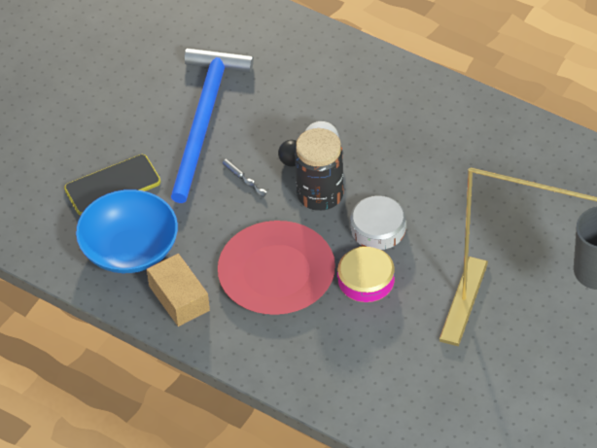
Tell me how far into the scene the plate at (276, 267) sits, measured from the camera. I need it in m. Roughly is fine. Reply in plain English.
It's about 3.3 meters away.
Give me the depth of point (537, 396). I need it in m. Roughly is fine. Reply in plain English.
Its depth is about 3.1 meters.
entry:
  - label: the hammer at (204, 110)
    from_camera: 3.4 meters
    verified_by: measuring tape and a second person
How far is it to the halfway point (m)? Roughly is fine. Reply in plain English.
Going by the figure you gave, it's 1.7 meters.
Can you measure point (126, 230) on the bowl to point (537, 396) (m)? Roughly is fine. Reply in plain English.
Straight line: 0.7 meters.
